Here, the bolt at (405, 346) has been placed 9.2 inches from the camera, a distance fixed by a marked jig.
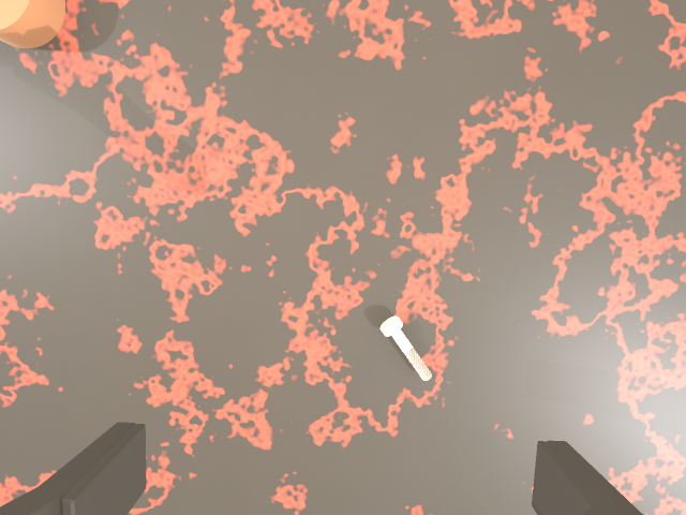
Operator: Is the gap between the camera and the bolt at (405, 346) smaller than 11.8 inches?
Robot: Yes.
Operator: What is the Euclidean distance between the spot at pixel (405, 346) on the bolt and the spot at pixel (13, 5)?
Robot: 9.6 inches.
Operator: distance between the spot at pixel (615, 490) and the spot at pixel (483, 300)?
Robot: 5.8 inches.
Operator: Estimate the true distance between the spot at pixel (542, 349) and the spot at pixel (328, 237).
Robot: 5.4 inches.
